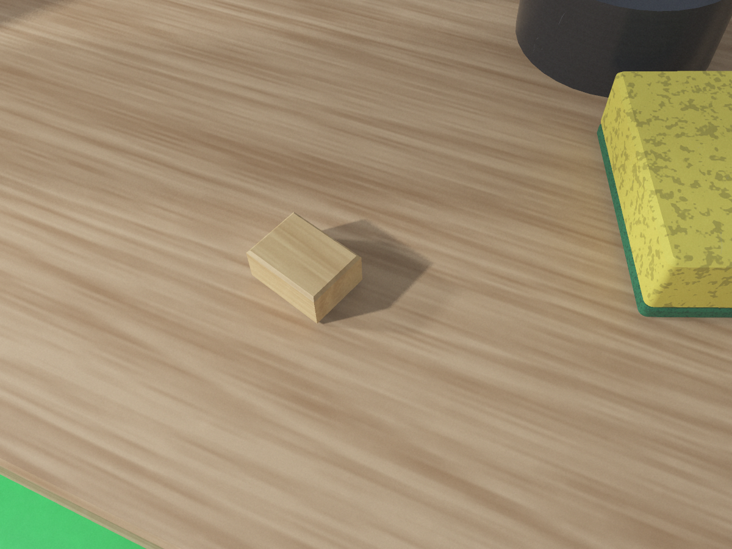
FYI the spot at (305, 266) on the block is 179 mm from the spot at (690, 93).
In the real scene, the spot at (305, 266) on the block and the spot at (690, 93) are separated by 179 mm, point to point.
